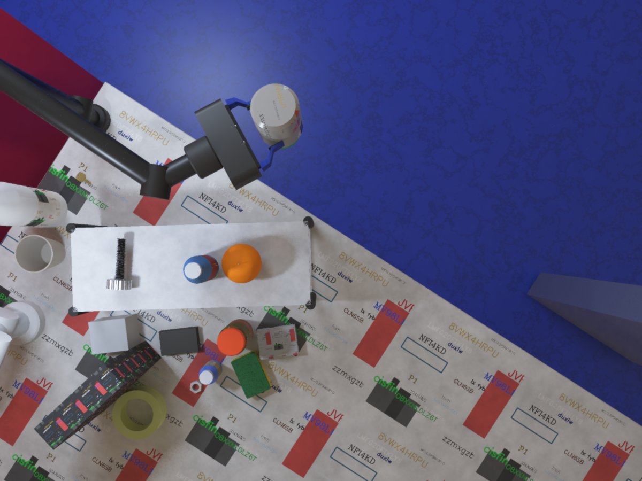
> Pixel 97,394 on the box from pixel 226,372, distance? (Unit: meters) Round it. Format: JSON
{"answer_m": 0.35}
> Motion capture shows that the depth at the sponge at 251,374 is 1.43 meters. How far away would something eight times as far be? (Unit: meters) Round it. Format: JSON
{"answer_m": 11.44}
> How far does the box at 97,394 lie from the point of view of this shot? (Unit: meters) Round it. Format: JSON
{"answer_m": 1.18}
